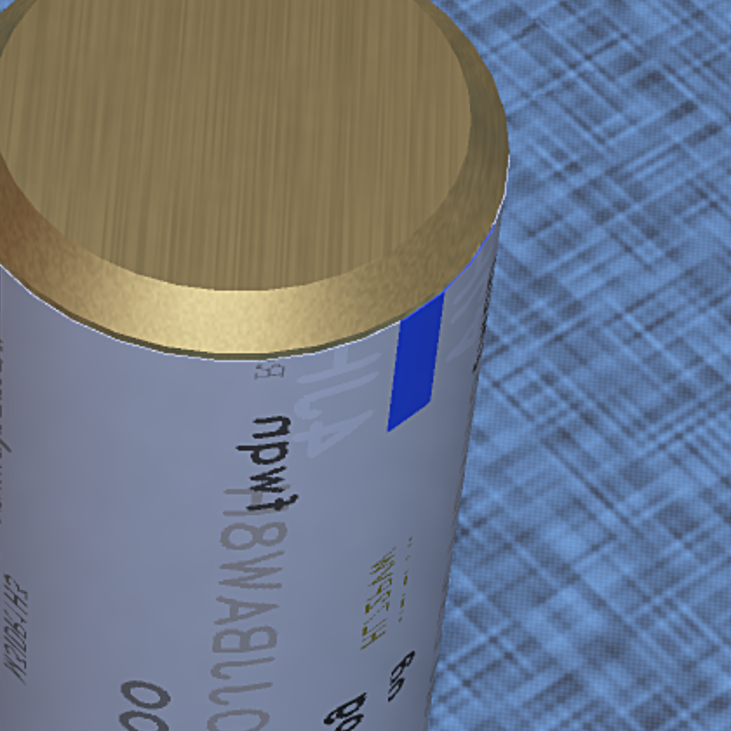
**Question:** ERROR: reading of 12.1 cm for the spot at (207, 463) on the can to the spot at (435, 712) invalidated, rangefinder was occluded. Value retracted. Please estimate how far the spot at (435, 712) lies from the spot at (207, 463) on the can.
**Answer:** approximately 12.7 cm

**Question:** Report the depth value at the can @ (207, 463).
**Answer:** approximately 39.7 cm

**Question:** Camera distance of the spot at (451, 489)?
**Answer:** approximately 42.7 cm

